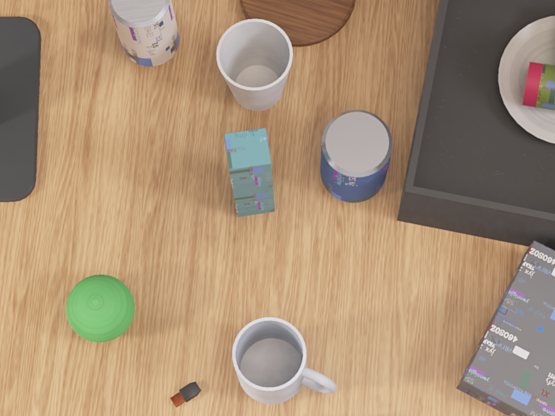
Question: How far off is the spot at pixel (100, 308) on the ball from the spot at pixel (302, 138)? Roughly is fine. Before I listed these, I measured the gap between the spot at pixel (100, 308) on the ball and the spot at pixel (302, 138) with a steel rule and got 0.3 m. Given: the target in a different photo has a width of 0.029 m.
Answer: 0.3 m.

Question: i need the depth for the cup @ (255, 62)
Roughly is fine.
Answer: 1.5 m.

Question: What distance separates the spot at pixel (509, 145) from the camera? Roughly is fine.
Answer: 1.5 m.

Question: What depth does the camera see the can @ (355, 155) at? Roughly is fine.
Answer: 1.4 m.

